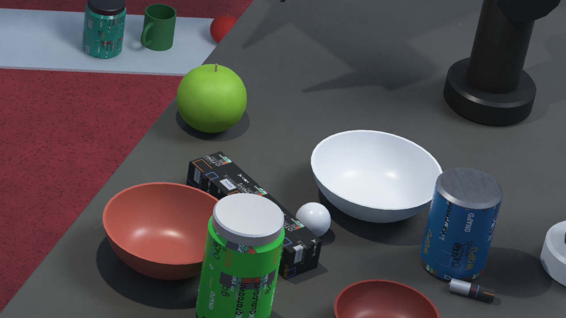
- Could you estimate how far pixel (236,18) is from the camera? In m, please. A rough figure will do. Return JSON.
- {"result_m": 4.2}
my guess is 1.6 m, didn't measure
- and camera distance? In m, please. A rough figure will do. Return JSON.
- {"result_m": 4.2}
